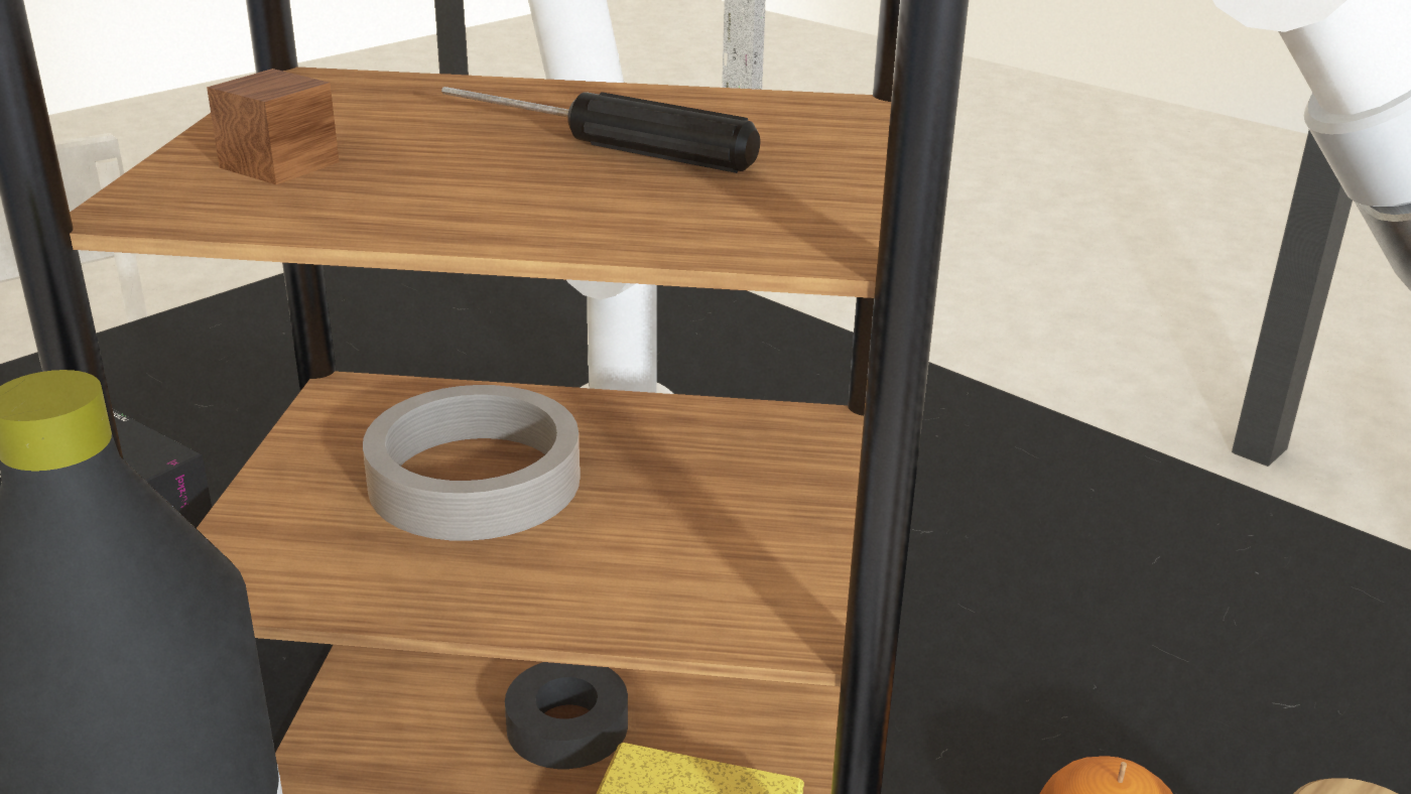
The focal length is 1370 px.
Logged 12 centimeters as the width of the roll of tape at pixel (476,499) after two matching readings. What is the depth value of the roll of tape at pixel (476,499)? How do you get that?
True size ≈ 12.0 cm (given)
Endpoints: (366, 471), (578, 453)
Size in the image = √((578 − 366)² + (471 − 453)²) = 213 px
Distance = focal length × true size ÷ size in the image = 1370 × 12.0 ÷ 213 = 77.2 cm
